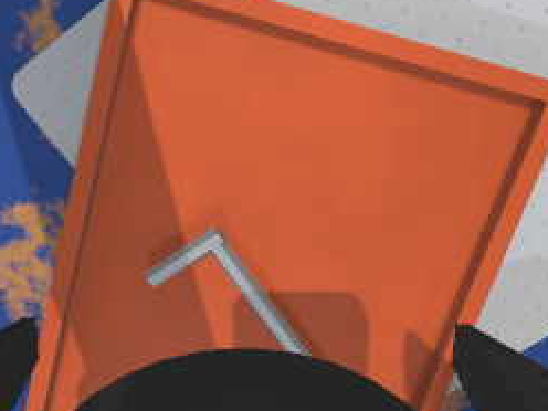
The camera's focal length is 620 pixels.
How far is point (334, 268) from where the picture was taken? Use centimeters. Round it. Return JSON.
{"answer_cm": 24}
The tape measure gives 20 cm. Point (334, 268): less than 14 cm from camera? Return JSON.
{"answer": false}
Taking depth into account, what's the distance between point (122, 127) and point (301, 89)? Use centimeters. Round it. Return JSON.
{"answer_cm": 6}
